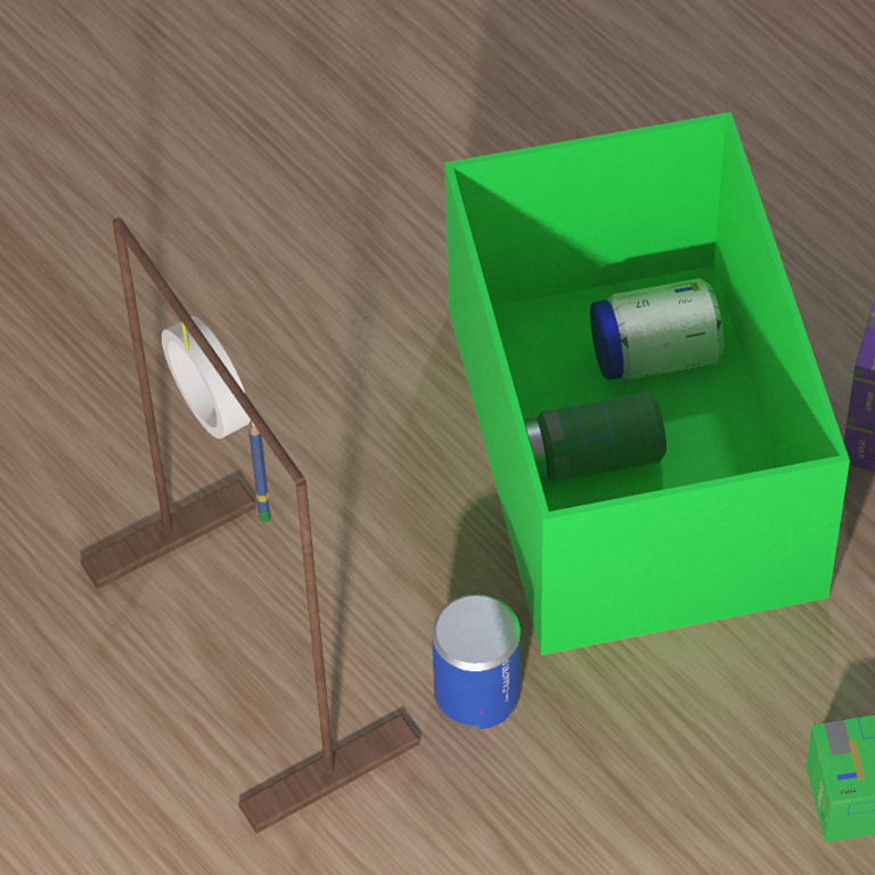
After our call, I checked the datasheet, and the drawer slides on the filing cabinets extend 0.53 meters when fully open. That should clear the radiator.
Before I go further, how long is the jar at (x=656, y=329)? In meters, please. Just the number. 0.12
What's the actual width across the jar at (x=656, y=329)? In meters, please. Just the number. 0.08
